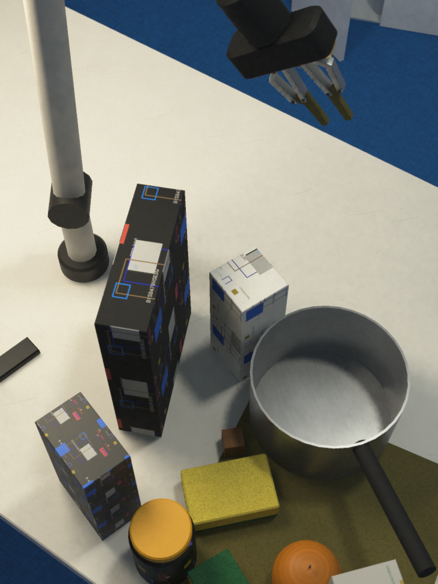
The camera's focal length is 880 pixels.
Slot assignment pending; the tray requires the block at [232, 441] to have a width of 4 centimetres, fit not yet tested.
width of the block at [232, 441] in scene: 3 centimetres
